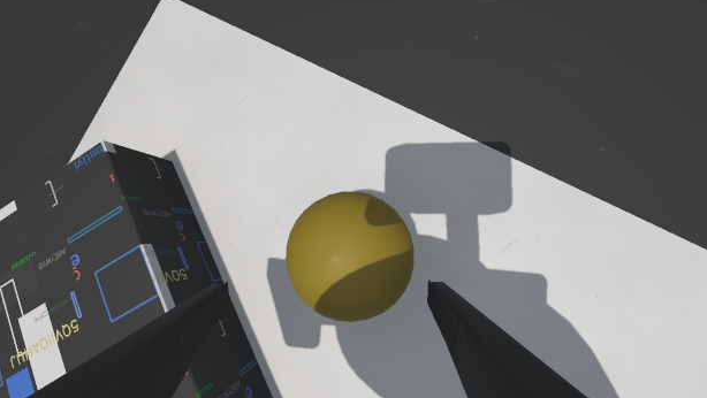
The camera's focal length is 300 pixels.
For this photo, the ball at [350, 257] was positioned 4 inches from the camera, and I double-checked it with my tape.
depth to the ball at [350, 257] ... 4 inches
